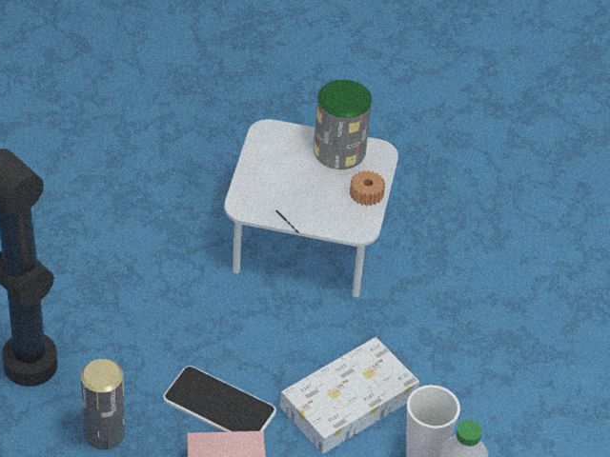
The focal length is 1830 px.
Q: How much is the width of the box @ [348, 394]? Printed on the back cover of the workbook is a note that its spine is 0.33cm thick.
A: around 10cm
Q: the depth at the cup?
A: around 236cm
